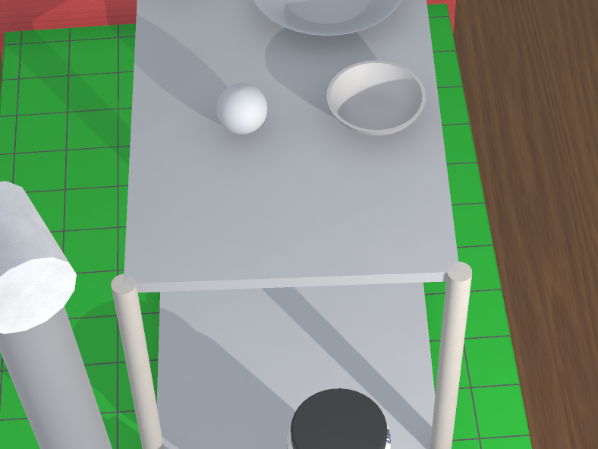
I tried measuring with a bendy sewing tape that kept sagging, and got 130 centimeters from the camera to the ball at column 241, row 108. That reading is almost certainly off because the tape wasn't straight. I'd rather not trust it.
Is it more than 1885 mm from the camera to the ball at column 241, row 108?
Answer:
no
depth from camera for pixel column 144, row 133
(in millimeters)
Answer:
1295 mm
